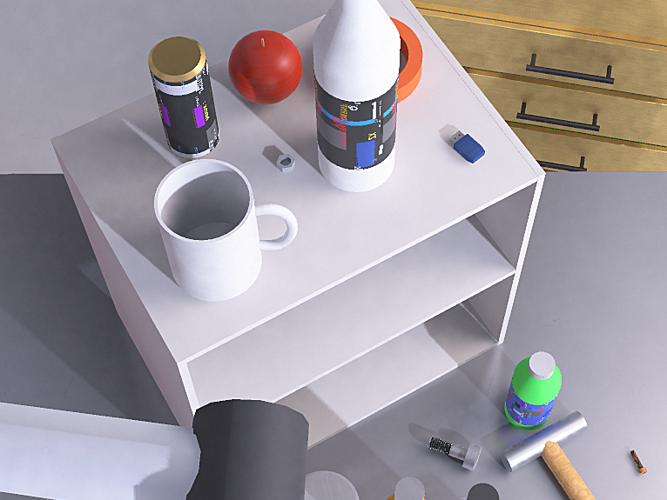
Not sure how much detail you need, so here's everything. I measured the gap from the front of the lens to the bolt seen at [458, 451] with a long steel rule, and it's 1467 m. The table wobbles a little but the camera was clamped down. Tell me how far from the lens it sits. Roughly 1467 mm. The 1467 m figure must have the wrong number or unit.
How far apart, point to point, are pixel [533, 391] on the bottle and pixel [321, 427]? Approximately 267 mm.
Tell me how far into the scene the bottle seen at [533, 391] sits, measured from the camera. Approximately 1414 mm.
